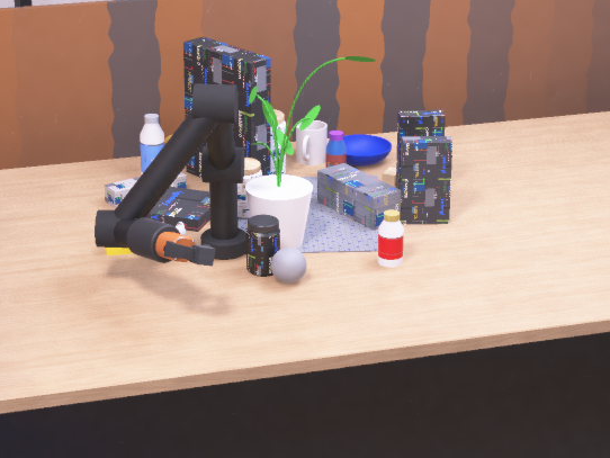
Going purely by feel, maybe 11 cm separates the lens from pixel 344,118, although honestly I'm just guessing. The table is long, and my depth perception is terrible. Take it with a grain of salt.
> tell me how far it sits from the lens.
399 cm.
